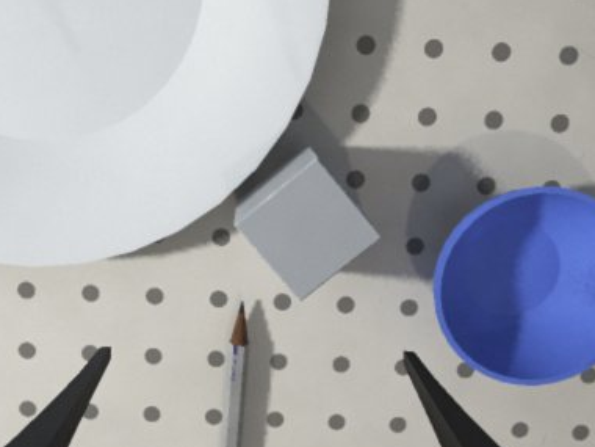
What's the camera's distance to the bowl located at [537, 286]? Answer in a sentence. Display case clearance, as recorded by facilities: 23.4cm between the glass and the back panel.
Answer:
The range from the camera to the bowl located at [537, 286] is 30.4cm.
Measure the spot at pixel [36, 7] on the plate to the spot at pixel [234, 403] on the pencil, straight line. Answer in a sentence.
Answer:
Measured in 3D, the distance from the spot at pixel [36, 7] on the plate to the spot at pixel [234, 403] on the pencil is 21.2cm.
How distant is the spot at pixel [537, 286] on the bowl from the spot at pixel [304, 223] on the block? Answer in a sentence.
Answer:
A straight line from the spot at pixel [304, 223] on the block to the spot at pixel [537, 286] on the bowl would be 13.3cm long.
